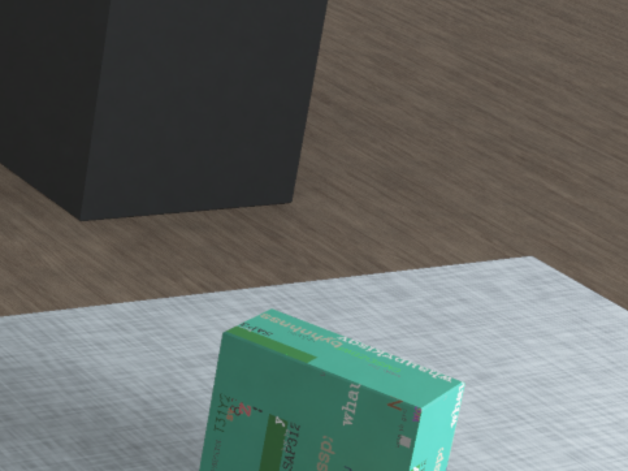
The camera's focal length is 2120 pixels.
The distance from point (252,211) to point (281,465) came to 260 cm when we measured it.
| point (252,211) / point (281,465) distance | 260 cm. |
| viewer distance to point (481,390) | 111.3 cm. |
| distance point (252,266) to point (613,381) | 196.9 cm. |
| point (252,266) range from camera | 310.8 cm. |
